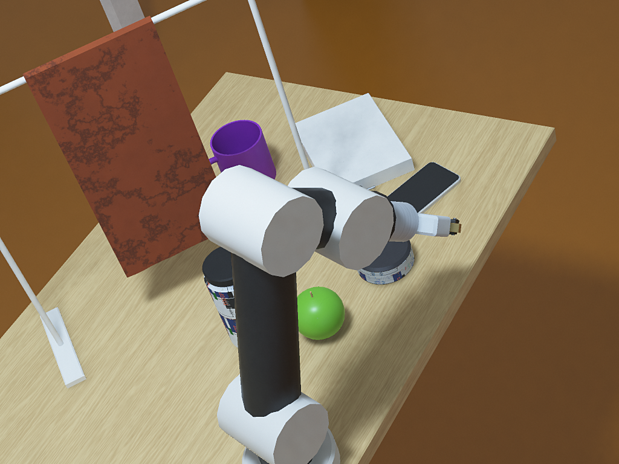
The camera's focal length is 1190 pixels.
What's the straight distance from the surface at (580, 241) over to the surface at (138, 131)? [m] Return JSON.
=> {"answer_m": 1.47}
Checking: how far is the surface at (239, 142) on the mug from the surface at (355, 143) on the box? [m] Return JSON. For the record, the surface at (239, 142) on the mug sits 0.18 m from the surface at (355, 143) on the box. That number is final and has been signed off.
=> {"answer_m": 0.18}
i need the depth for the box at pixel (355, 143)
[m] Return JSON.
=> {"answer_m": 1.79}
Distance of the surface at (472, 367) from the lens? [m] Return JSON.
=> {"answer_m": 2.45}
